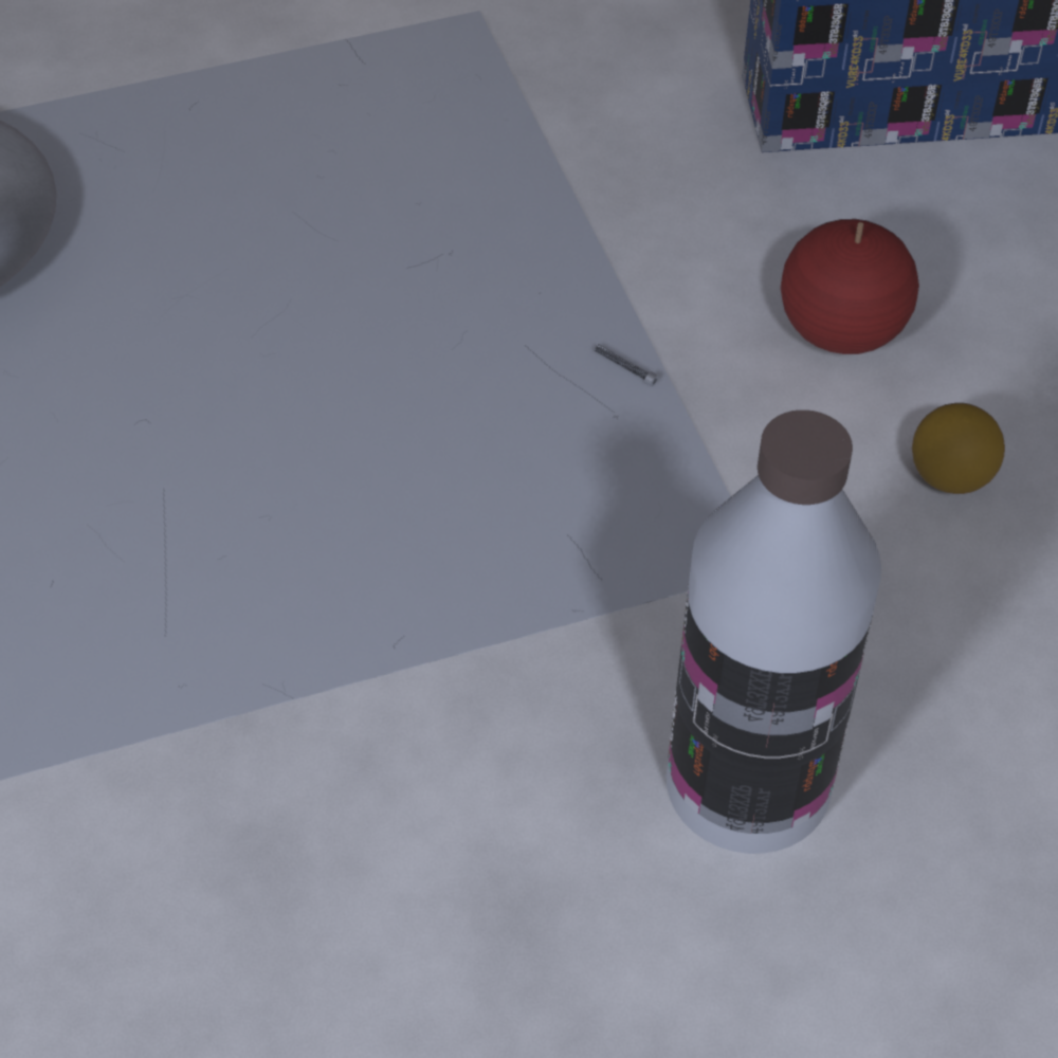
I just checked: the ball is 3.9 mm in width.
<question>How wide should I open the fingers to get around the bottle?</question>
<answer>approximately 6.4 centimetres</answer>
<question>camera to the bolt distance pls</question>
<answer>approximately 103.2 centimetres</answer>
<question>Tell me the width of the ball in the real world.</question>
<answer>Roughly 3.9 centimetres. The 3.9 mm figure must have the wrong number or unit.</answer>
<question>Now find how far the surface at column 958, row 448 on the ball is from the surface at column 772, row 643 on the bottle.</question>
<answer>approximately 23 centimetres</answer>
